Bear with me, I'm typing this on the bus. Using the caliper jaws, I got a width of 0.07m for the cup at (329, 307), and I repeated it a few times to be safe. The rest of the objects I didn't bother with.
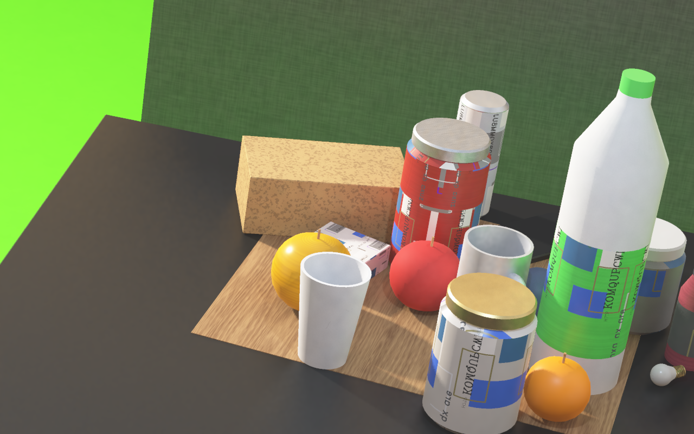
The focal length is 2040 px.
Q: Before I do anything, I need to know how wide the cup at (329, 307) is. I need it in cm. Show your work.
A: Physical size = 7.0 cm, as given
No estimate is needed, so the answer is 7.0 cm.
